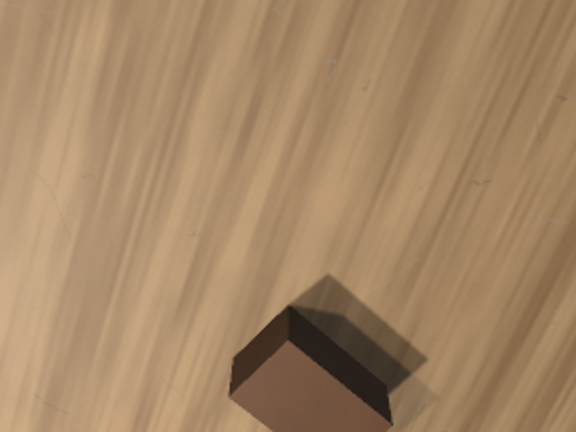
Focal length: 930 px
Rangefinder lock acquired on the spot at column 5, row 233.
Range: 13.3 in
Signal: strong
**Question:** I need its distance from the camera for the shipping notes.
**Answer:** You said it's 13.3 in.

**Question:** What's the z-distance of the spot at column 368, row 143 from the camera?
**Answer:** The camera is 12.8 in from the spot at column 368, row 143.

